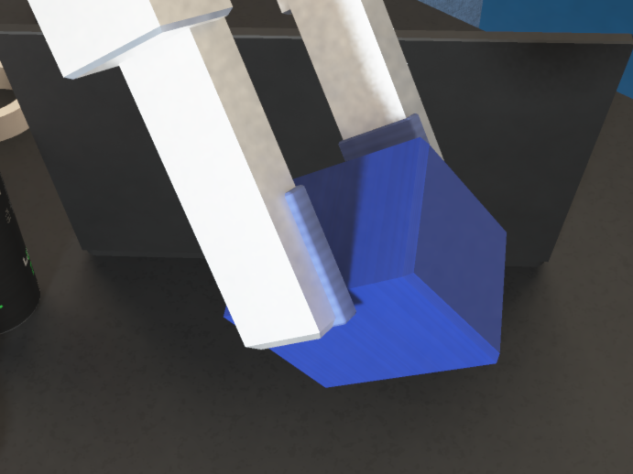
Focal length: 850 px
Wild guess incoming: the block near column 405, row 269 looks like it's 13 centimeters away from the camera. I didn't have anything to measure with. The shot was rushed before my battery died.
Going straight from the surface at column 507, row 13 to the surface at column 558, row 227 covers 201.3 centimeters.
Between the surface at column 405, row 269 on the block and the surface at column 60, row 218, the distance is 56.3 centimeters.
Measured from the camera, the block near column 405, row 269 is 16.2 centimeters away.
